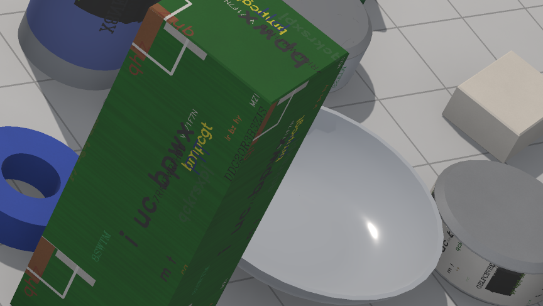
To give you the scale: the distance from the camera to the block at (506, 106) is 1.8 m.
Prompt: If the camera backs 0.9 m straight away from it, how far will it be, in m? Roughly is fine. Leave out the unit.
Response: 2.7

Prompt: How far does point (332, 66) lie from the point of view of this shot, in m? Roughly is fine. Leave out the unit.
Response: 1.5

